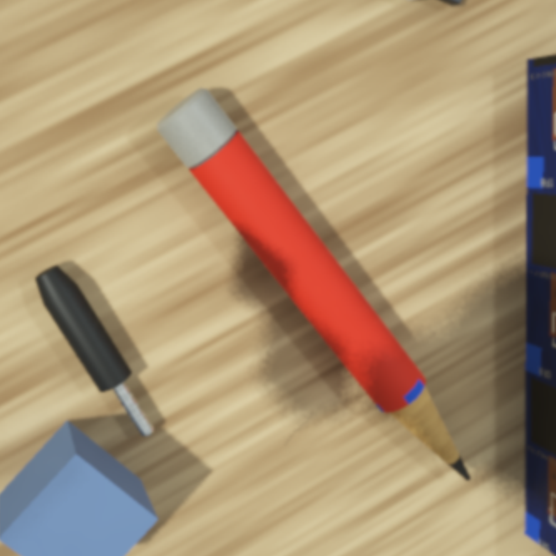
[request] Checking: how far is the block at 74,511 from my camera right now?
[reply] 206 millimetres.
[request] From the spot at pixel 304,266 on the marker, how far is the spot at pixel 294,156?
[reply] 33 millimetres.
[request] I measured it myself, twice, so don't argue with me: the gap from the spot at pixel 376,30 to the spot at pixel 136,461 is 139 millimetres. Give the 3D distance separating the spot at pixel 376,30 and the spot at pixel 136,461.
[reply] 139 millimetres.
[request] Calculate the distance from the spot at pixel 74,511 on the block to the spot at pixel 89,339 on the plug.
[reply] 44 millimetres.
